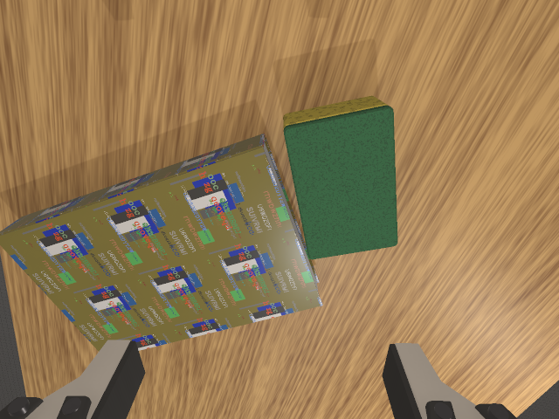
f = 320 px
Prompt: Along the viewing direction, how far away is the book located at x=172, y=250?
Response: The camera is 230 mm from the book located at x=172, y=250.

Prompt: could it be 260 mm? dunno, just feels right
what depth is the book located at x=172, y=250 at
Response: It's 230 mm away.

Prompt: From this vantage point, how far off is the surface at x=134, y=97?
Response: The depth is 207 mm.

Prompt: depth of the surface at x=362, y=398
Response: Somewhere near 364 mm.

